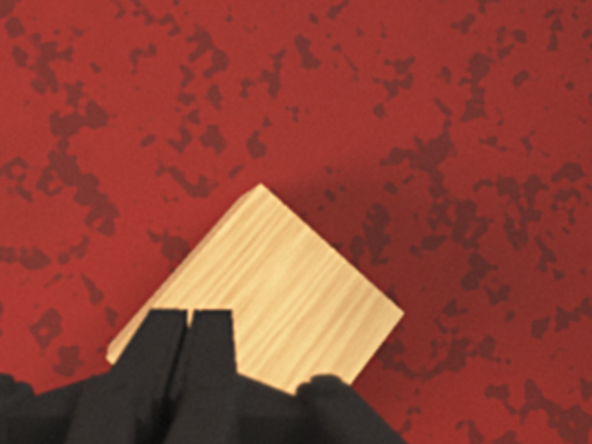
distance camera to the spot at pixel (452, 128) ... 23 centimeters
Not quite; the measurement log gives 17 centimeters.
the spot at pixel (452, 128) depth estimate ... 17 centimeters
